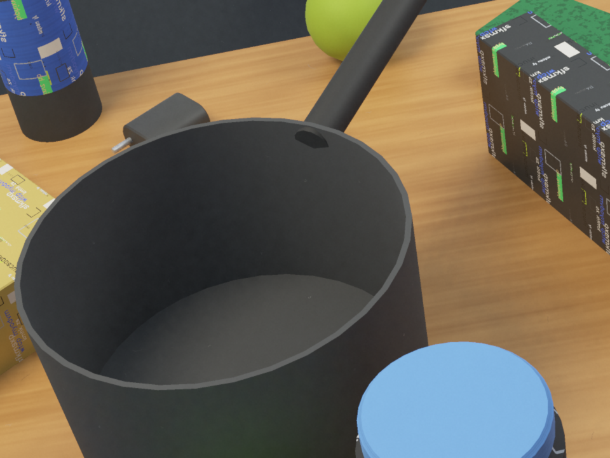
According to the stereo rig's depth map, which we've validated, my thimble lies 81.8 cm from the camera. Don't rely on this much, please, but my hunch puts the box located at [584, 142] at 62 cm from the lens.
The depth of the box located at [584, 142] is 79.6 cm.
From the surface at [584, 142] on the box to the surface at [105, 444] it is 30.6 cm.
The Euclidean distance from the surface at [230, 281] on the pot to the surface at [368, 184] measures 13.2 cm.
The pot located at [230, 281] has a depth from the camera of 86.1 cm.
